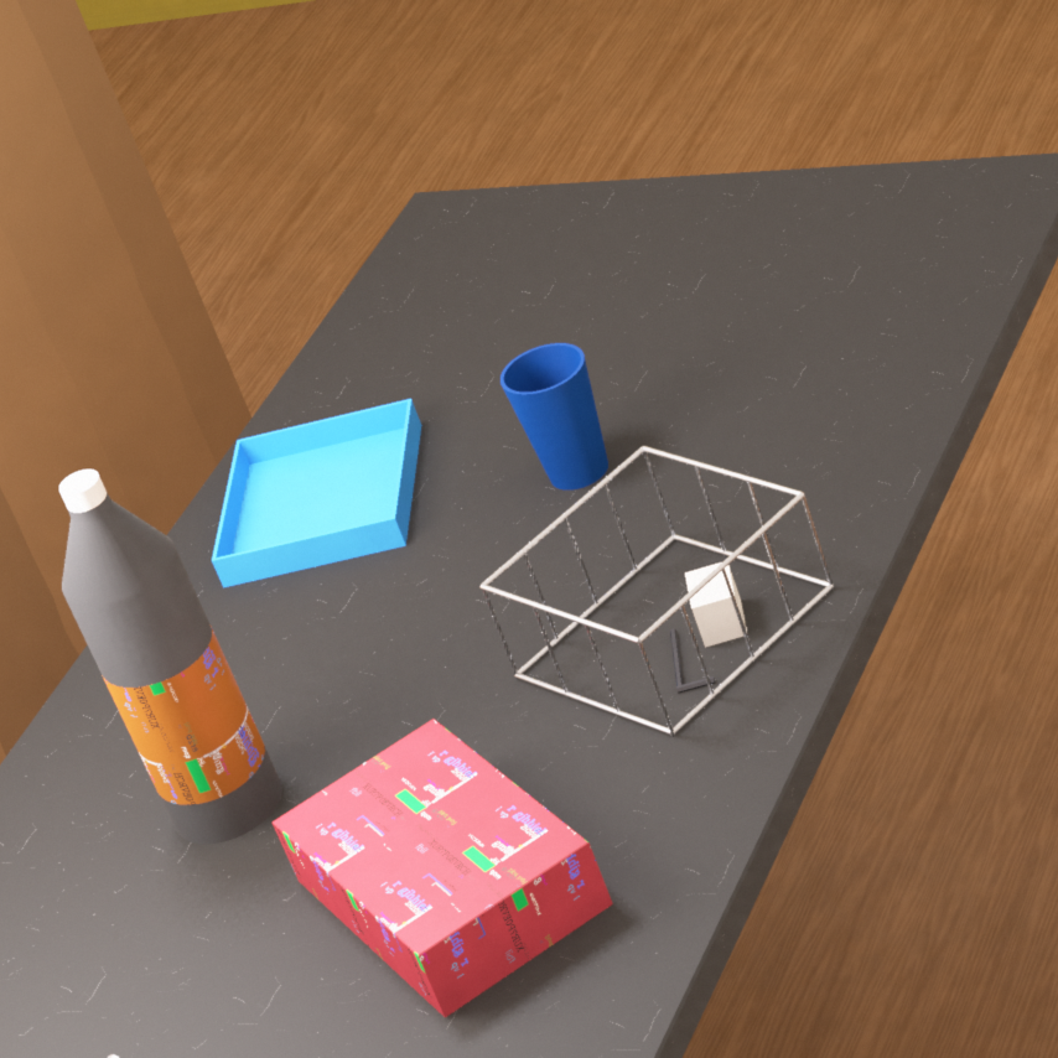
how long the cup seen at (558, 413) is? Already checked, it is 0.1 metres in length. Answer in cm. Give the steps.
Real span = 10.0 cm (given)
Answer: 10.0 cm
